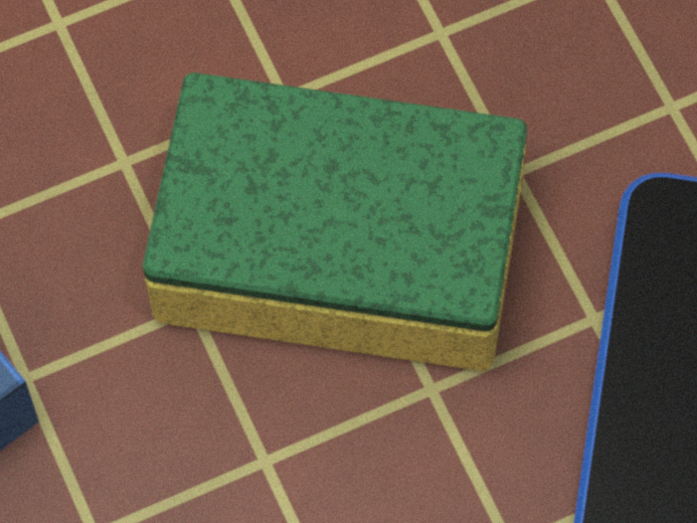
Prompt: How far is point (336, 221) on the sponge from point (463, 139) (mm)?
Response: 38 mm

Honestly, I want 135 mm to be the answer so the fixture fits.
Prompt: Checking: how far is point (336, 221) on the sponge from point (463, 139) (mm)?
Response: 38 mm

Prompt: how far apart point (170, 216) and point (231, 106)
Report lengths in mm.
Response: 33 mm

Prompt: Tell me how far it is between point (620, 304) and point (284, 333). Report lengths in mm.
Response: 83 mm

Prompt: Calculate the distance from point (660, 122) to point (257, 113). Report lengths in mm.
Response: 108 mm

